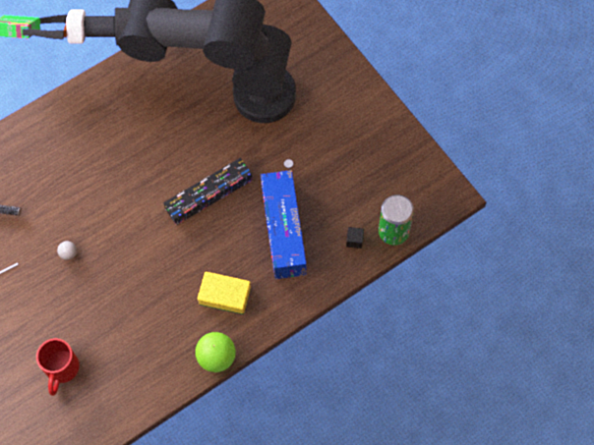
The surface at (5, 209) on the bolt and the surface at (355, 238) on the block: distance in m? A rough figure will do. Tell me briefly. Around 0.8m.
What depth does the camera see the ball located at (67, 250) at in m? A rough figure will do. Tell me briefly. Somewhere near 2.4m.
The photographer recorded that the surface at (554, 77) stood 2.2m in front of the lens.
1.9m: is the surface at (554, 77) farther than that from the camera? yes
